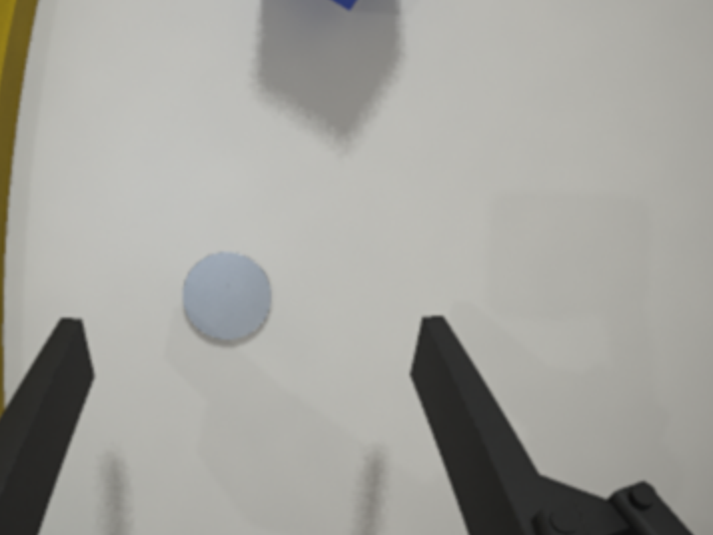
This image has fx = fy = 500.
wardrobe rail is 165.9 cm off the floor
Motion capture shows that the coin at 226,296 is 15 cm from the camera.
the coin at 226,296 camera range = 15 cm.
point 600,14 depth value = 17 cm.
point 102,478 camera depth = 15.1 cm.
